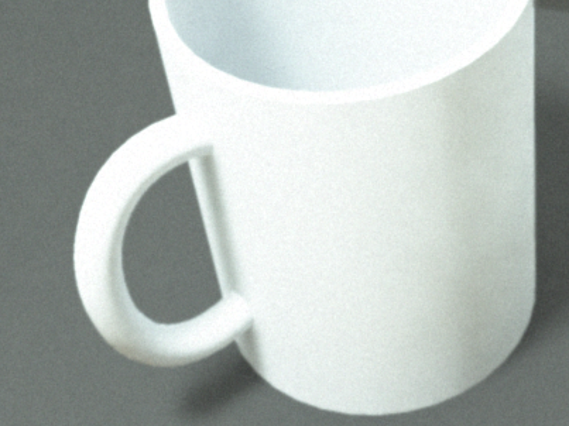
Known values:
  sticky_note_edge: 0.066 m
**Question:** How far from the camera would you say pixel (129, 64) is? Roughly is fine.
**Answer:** 0.46 m

